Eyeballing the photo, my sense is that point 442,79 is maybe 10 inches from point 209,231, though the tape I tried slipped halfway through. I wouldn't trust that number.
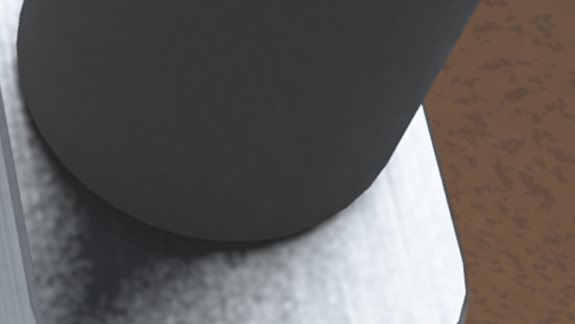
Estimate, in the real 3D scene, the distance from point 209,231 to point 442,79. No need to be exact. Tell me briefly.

I get 7 inches.

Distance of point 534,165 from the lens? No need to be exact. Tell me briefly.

Depth: 20 inches.

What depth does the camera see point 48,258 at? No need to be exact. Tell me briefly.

About 12 inches.

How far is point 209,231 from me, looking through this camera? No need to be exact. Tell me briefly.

Maybe 13 inches.

